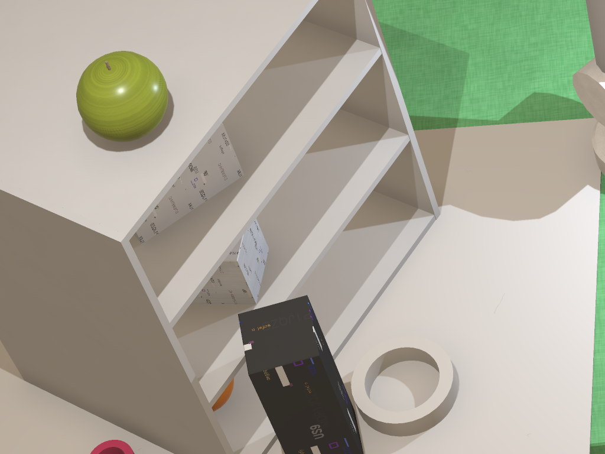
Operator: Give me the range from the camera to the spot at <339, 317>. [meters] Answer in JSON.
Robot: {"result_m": 2.49}
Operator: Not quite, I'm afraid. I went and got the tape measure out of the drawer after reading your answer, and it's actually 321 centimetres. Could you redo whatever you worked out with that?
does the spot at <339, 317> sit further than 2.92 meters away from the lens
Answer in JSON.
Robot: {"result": true}
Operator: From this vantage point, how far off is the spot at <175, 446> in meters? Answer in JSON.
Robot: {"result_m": 3.13}
